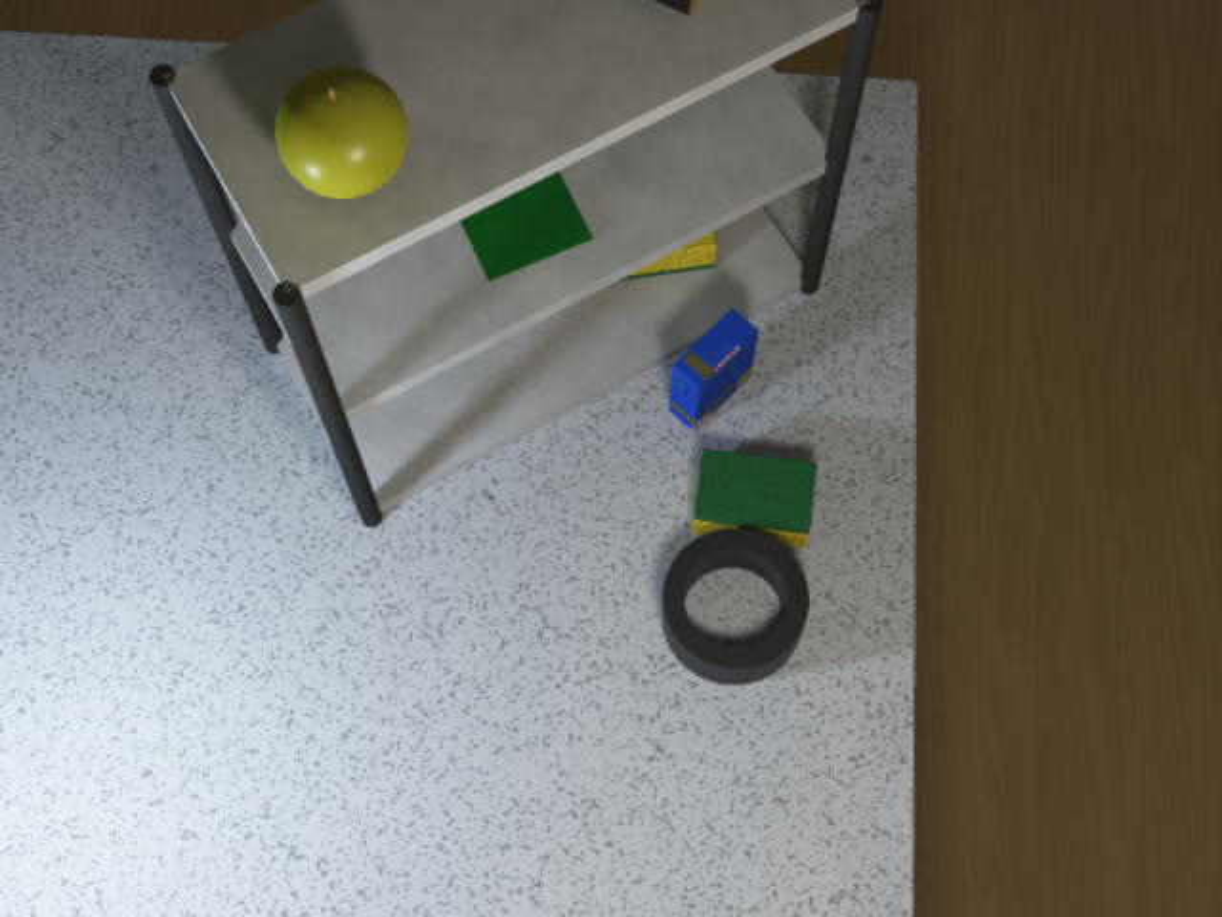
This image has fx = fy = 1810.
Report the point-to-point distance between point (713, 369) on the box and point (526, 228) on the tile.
0.19 m
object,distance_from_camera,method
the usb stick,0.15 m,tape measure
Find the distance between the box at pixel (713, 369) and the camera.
1.35 m
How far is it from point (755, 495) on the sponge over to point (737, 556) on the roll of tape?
0.05 m
